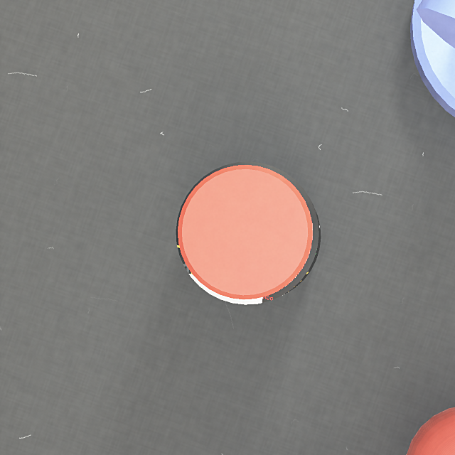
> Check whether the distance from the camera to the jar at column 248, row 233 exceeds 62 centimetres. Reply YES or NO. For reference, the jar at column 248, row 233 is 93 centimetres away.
YES
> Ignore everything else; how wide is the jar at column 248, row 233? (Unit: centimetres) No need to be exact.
8 centimetres
